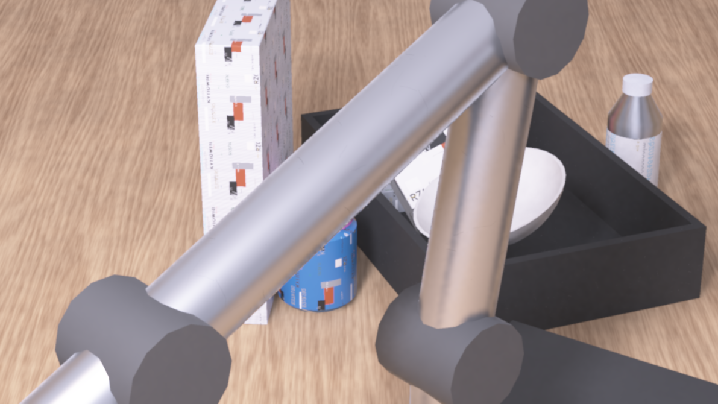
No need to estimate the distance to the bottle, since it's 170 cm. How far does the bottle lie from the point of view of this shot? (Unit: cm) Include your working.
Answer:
Depth = 170.0 cm (from the question)
No estimate is needed, so the answer is 170.0 cm.
